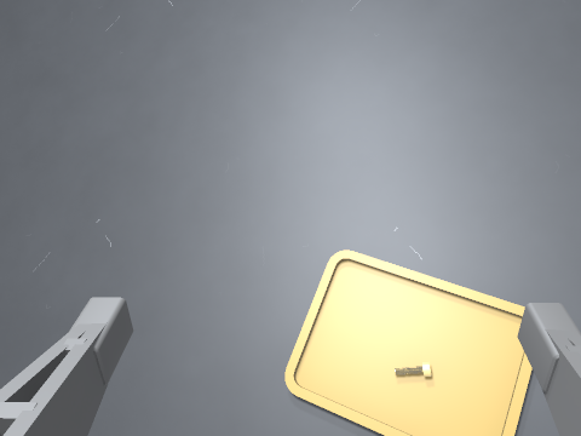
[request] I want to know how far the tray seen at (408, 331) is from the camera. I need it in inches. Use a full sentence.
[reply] The tray seen at (408, 331) sits 16.3 inches from the camera.
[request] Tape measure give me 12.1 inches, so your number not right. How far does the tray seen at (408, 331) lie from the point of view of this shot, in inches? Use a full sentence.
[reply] The distance from the camera to the tray seen at (408, 331) is 12.1 inches.
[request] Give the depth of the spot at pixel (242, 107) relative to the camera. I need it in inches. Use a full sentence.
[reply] The z-distance from the camera to the spot at pixel (242, 107) is 16 inches.
